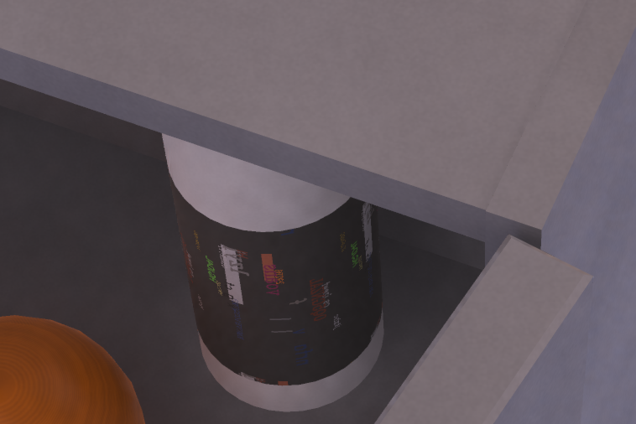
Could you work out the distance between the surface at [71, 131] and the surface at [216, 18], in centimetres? 35.4 centimeters
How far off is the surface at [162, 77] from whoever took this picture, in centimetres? 36.2 centimeters
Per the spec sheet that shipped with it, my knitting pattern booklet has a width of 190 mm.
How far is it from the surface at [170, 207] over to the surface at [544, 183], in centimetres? 36.1 centimeters
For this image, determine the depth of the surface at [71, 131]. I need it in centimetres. 71.7 centimeters
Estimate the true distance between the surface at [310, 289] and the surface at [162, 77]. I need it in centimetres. 25.1 centimeters
